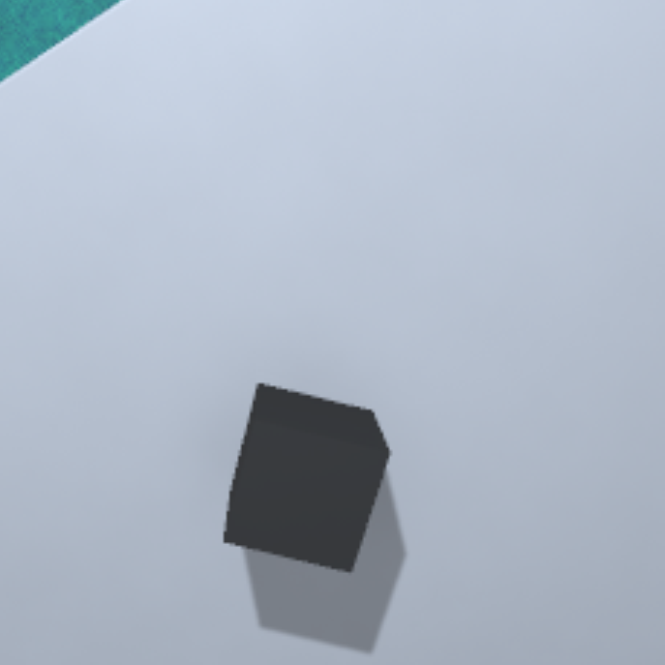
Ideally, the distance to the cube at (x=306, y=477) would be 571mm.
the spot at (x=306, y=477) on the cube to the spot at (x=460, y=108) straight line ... 153mm
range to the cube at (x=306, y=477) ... 268mm
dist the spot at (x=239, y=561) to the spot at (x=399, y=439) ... 93mm
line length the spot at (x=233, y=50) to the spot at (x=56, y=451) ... 183mm
